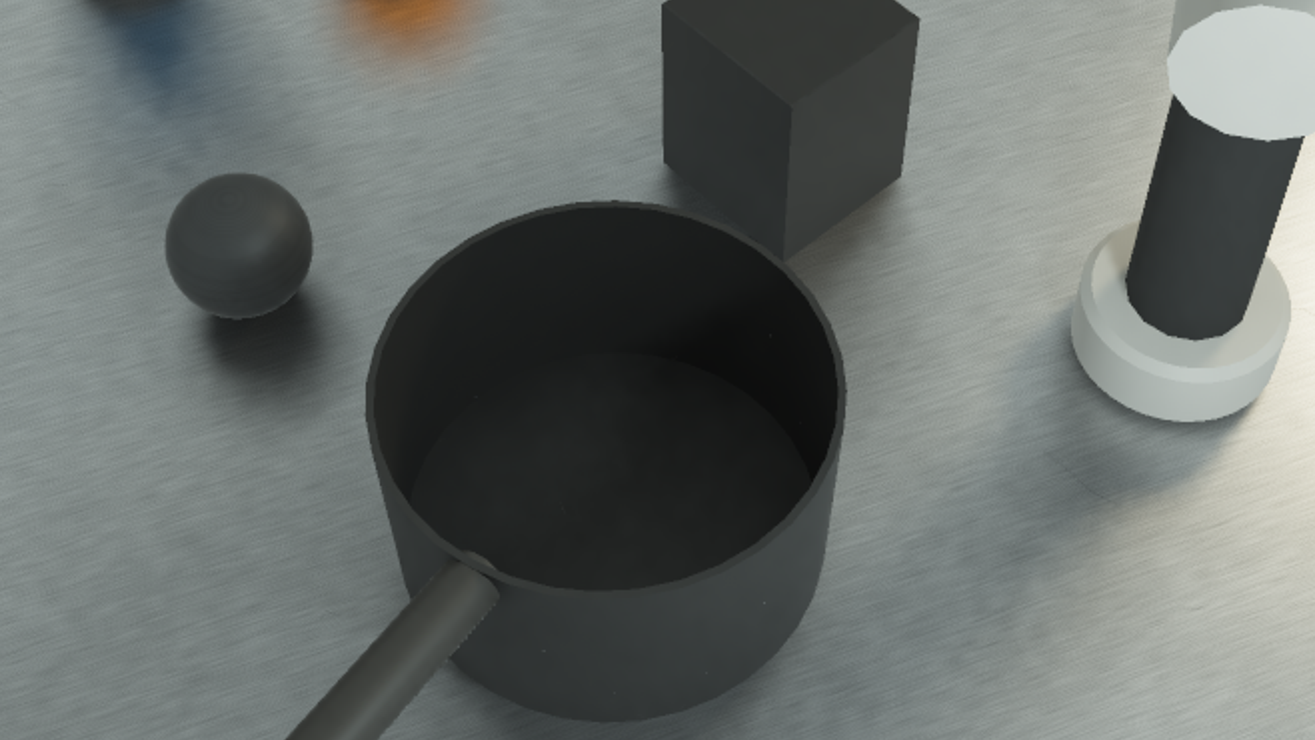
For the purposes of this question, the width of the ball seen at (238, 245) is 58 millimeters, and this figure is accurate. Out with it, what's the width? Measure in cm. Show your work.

True span ≈ 5.8 cm, as given
Answer: 5.8 cm
